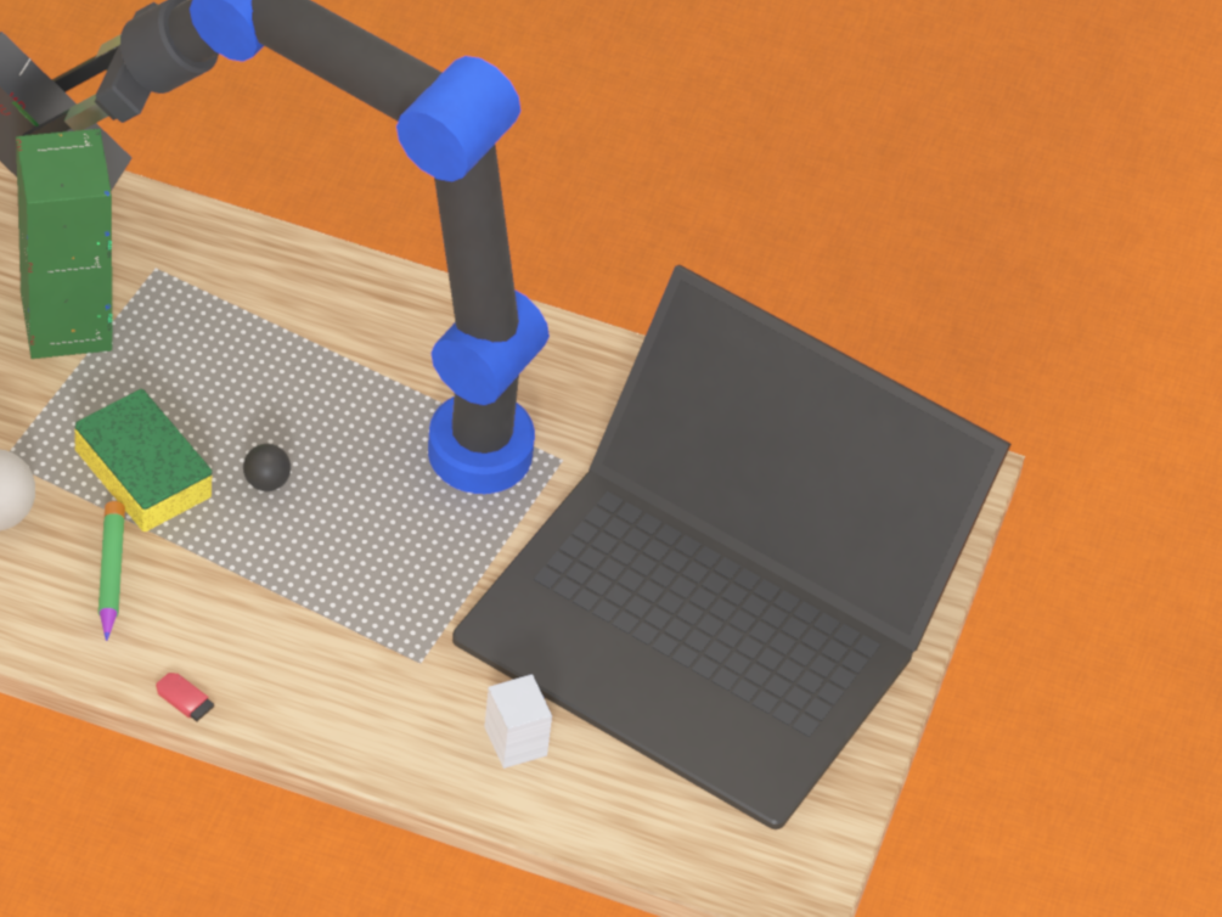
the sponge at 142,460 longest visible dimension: 0.11 metres
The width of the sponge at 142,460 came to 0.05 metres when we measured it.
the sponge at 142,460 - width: 0.05 metres
